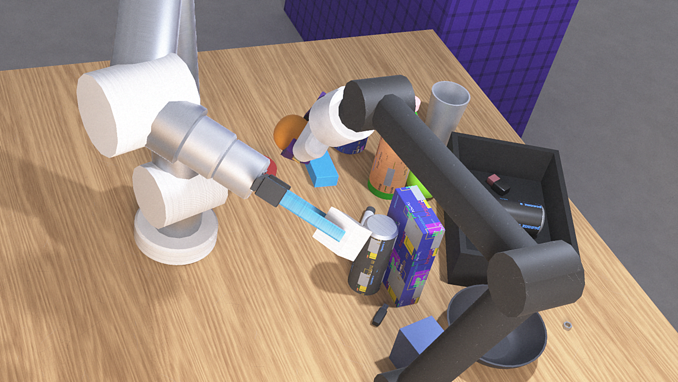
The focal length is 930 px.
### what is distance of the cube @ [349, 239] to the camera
The camera is 41.4 inches from the cube @ [349, 239].

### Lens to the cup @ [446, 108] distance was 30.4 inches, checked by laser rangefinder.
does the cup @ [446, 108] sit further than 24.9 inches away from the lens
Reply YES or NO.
YES

